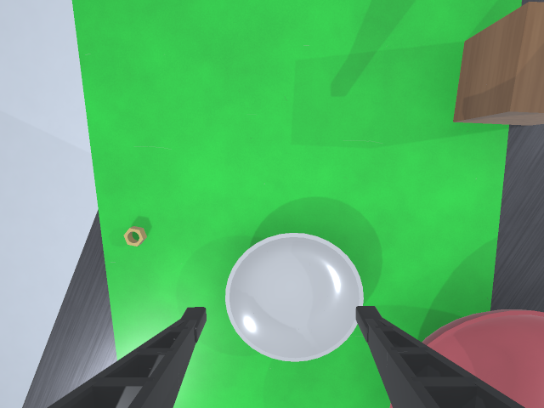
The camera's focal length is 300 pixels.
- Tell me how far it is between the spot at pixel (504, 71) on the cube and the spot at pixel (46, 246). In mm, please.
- About 1106mm.
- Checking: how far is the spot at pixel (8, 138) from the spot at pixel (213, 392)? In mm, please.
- Somewhere around 979mm.
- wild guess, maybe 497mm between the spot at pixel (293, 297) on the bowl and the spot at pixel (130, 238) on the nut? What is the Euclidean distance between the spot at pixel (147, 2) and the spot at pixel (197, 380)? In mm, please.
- That's roughly 285mm.
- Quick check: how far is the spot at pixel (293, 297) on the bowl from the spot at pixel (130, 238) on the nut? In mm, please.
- ~131mm
